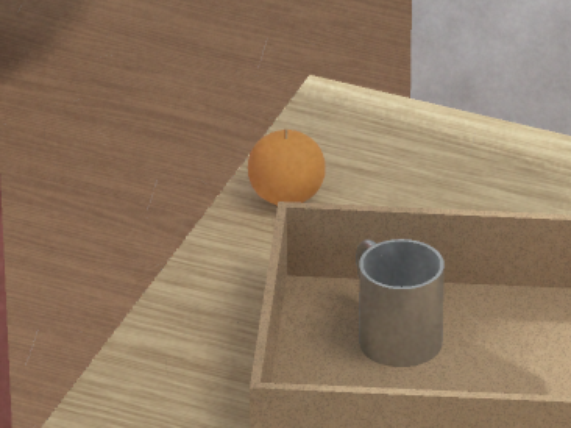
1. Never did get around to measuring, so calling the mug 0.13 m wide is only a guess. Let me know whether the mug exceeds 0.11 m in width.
No.
